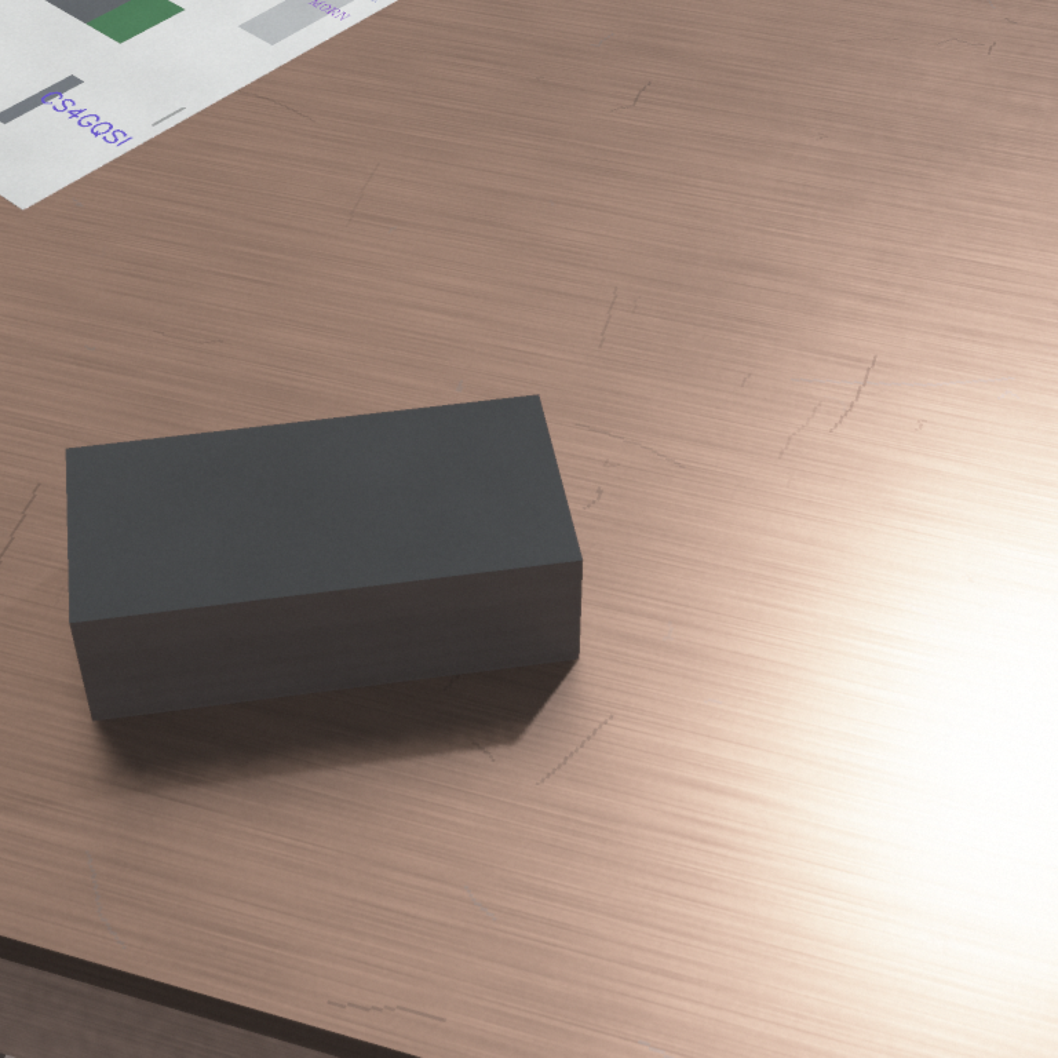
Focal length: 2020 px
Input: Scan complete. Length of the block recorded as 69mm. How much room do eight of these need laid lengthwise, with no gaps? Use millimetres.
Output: 552mm
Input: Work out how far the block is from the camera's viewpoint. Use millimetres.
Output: 275mm
